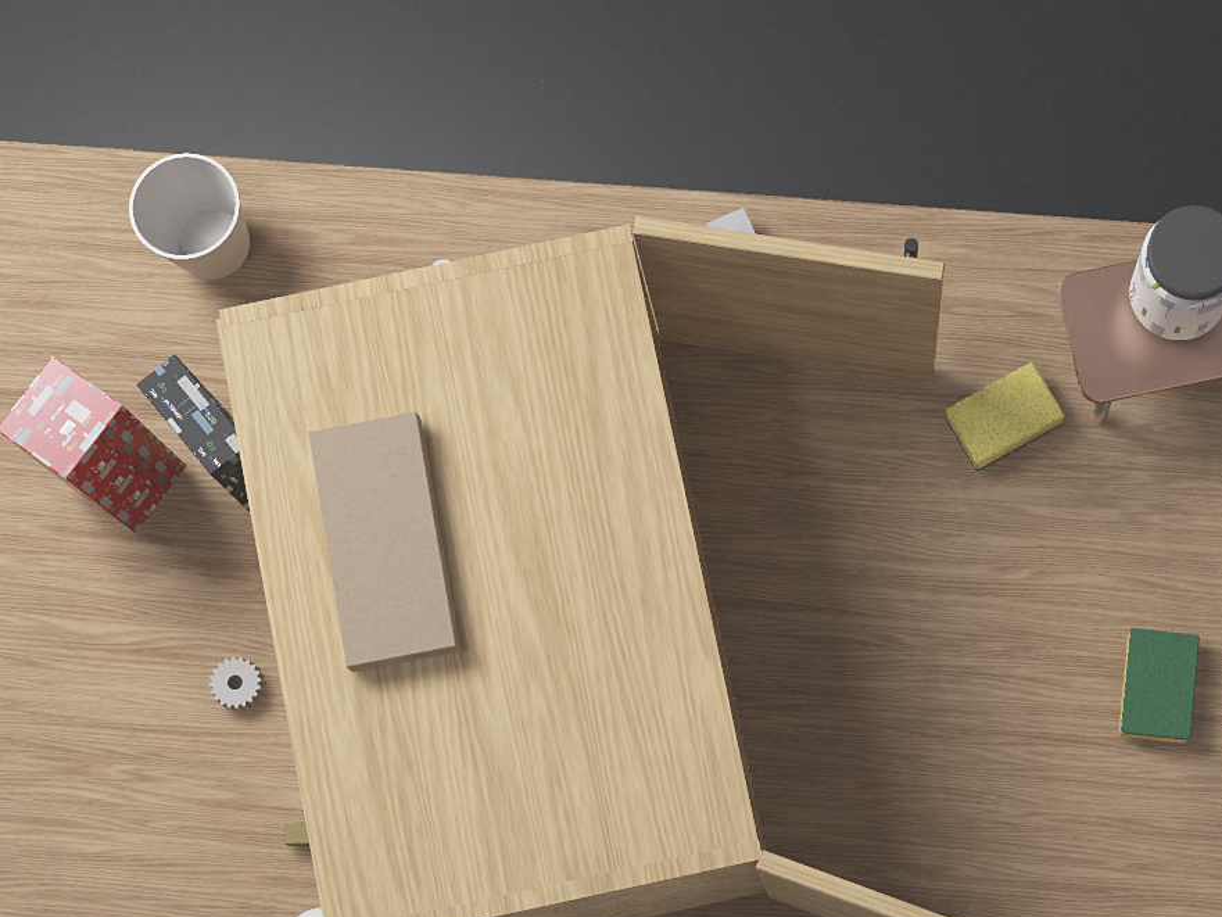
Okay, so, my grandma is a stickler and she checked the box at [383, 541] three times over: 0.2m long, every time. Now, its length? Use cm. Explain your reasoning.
Physical size ≈ 20.0 cm (your figure)
So the length is 20.0 cm.
